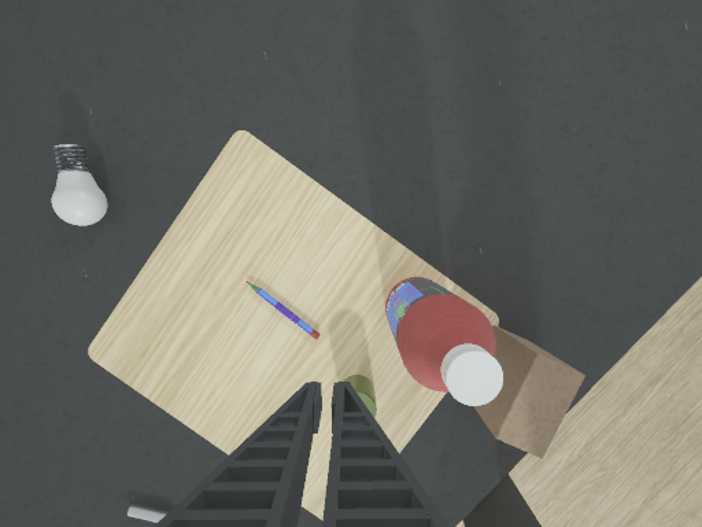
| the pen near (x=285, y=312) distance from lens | 38 centimetres. |
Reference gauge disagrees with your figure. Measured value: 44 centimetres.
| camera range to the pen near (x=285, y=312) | 44 centimetres. |
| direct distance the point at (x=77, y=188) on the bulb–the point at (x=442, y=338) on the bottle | 41 centimetres. |
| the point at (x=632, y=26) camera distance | 42 centimetres. |
